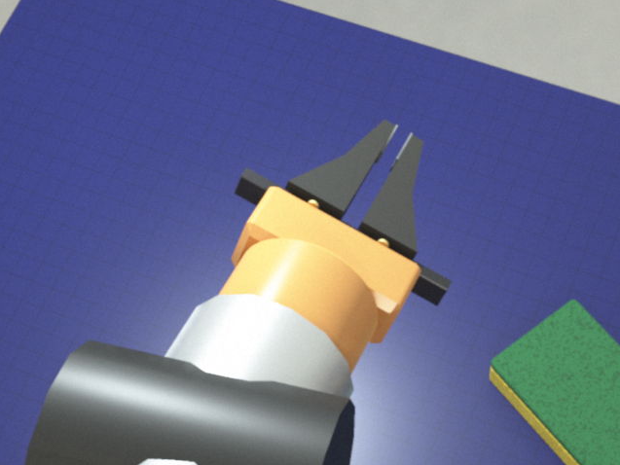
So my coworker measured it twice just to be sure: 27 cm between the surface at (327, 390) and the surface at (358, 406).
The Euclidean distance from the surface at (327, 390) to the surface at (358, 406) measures 27 cm.
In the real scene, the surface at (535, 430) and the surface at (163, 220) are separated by 23.2 cm, point to point.
